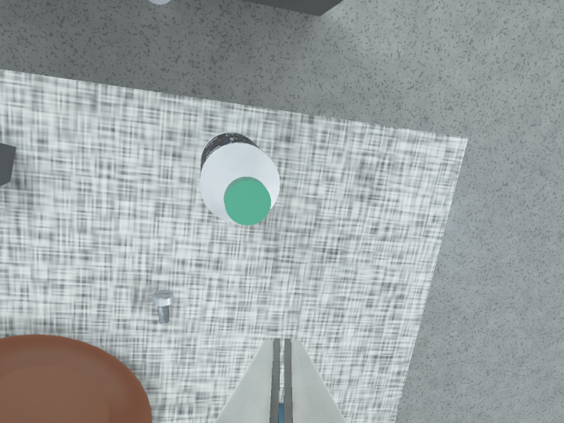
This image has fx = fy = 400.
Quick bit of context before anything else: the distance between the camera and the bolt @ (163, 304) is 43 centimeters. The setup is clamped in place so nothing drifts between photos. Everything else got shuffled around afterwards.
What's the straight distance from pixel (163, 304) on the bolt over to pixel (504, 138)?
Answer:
About 140.6 centimeters.
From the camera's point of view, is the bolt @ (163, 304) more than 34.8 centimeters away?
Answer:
Yes.
